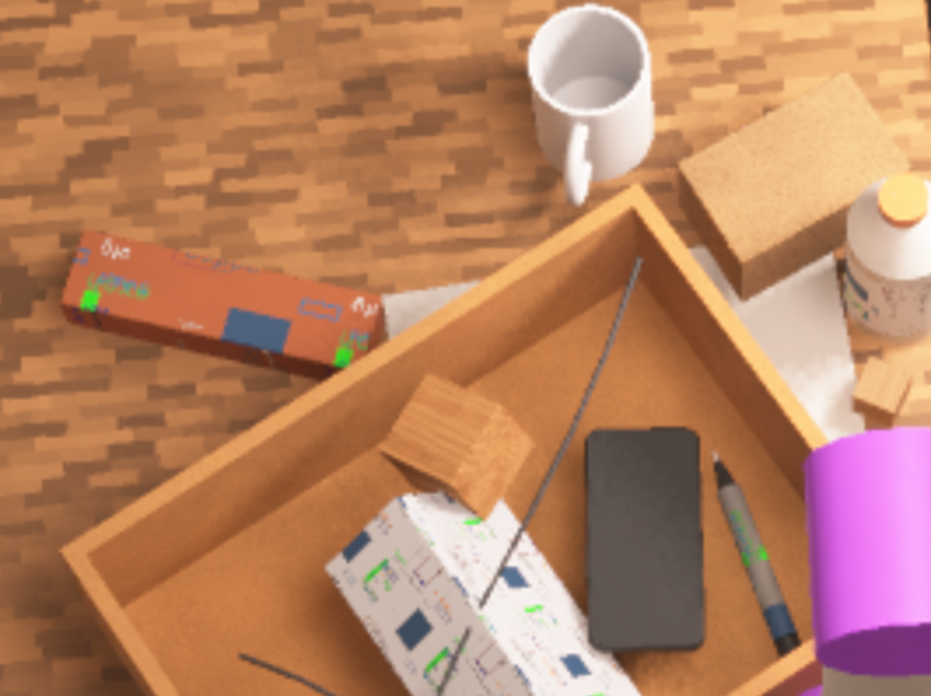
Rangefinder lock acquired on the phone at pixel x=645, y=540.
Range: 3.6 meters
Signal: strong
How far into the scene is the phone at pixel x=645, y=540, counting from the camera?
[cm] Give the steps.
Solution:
Distance = 360.0 cm (your figure)
No estimate is needed, so the answer is 360.0 cm.
